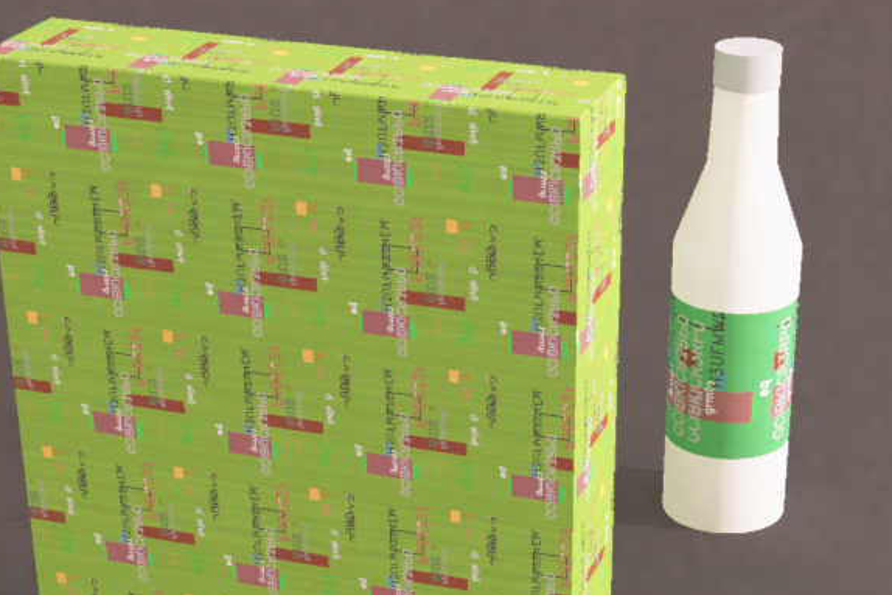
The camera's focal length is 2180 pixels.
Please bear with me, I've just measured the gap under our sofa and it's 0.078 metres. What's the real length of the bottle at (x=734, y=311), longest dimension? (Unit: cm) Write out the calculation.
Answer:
Distance from the camera ≈ 101.8 cm
Opposite edges: (724, 532), (746, 37)
Apparent size = √((746 − 724)² + (532 − 37)²) = 495 px
Real size = distance from the camera × apparent size / focal length = 101.8 × 495 / 2180 = 23.1 cm
